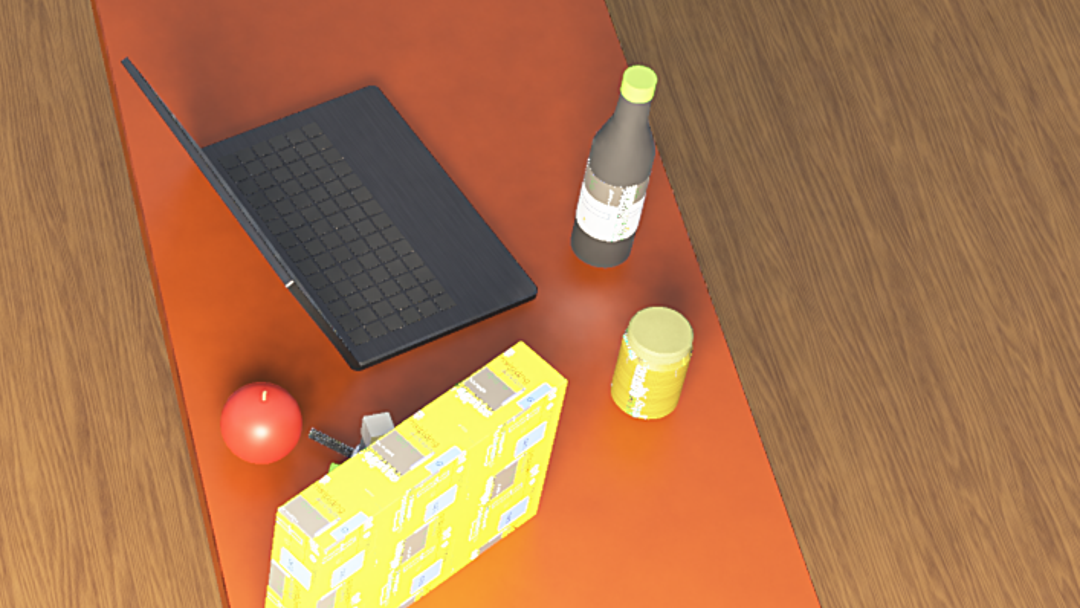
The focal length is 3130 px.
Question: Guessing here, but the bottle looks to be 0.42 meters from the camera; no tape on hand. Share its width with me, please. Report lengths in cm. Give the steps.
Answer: Distance ≈ 292.2 cm
Edge pixels: (588, 158), (650, 174)
Size in pixels = √((650 − 588)² + (174 − 158)²) = 64 px
Actual size = distance × size in pixels ÷ focal length = 292.2 × 64 ÷ 3130 = 6.0 cm
